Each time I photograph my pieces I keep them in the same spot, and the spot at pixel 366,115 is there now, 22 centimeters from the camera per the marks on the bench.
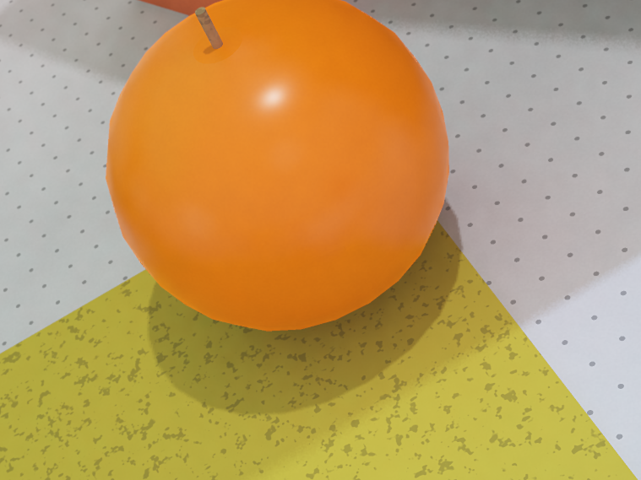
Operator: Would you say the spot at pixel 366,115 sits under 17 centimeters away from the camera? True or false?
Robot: False.
